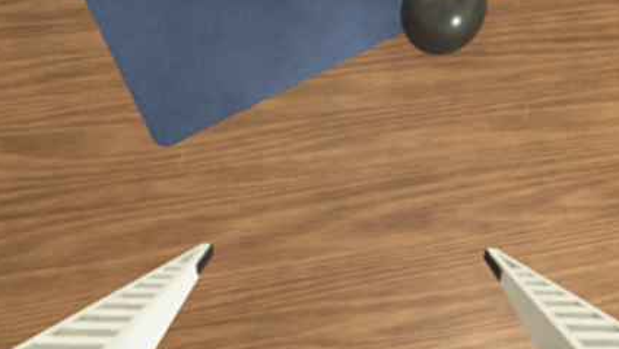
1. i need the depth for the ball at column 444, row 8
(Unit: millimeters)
235 millimeters
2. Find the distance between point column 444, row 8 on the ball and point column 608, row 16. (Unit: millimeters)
191 millimeters
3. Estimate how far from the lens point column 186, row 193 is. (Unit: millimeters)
288 millimeters
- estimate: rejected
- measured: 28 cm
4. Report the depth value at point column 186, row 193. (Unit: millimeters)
280 millimeters
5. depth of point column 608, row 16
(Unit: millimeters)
282 millimeters
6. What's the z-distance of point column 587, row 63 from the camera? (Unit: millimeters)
277 millimeters
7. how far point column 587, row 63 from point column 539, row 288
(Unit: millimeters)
289 millimeters
